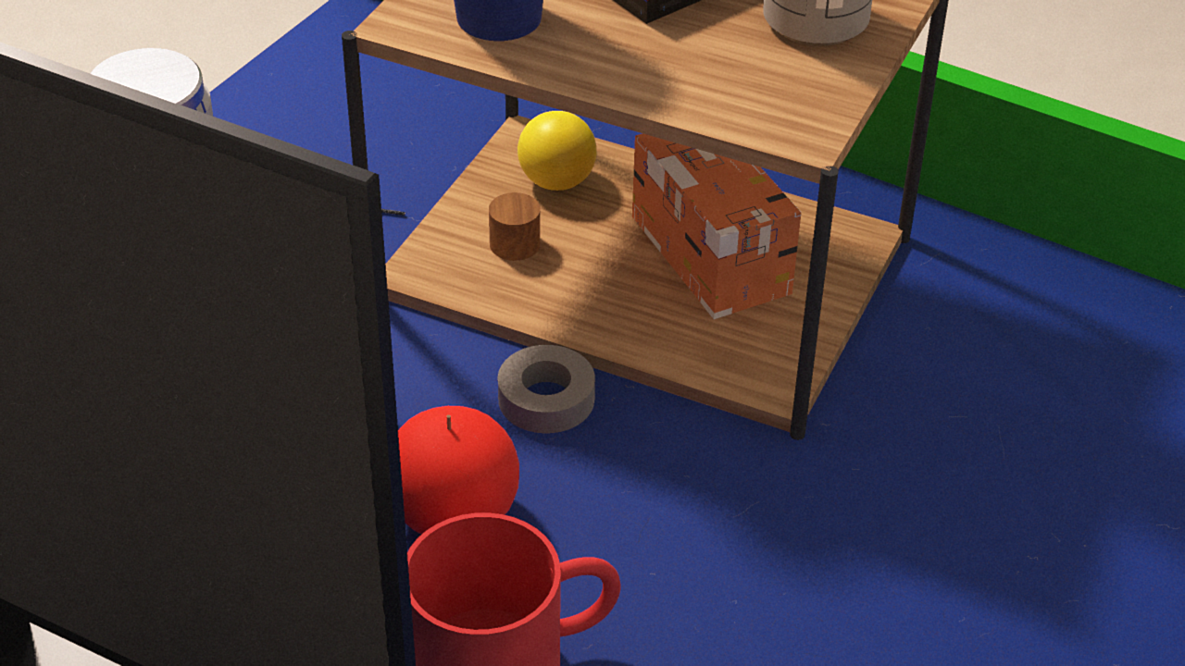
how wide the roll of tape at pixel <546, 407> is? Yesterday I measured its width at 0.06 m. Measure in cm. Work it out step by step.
Actual size = 6.0 cm (from the question)
There's nothing to calculate: the width is 6.0 cm.
